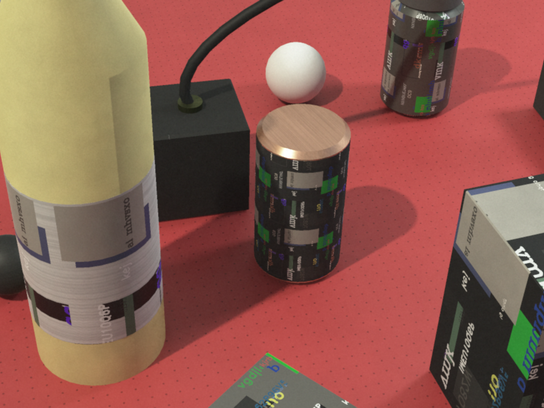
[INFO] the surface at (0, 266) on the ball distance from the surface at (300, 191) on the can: 21.5cm.
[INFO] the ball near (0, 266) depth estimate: 67.3cm.
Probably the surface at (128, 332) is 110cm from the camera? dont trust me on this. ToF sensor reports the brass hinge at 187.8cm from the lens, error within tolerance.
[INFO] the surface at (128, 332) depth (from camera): 61.8cm.
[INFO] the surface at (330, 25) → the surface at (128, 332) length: 51.9cm.
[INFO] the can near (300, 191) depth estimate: 65.8cm.
